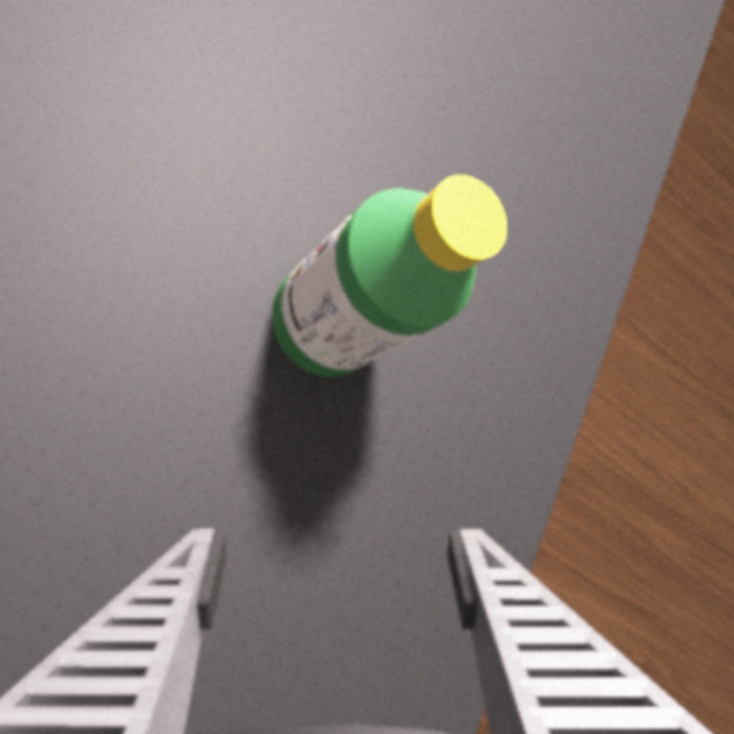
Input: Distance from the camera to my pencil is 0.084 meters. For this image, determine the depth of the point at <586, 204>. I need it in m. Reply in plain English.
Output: The depth is 0.458 meters.
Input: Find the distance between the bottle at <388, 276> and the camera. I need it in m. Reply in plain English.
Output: Its depth is about 0.258 meters.
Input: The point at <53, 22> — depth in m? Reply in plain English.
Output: I'd say 0.321 meters.
